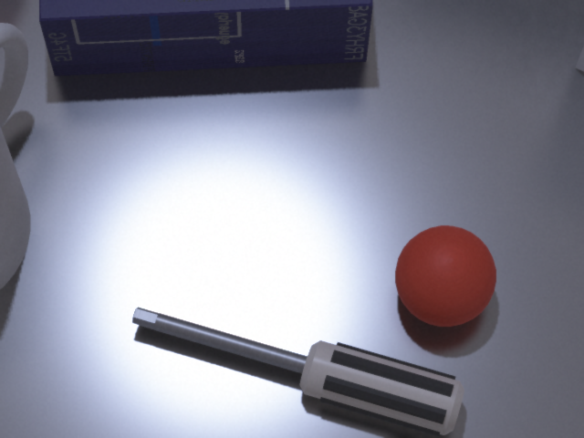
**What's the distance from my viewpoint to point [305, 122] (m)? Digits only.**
0.822

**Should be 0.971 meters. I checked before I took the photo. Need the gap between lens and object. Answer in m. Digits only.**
0.971

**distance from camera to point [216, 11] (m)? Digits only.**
0.915

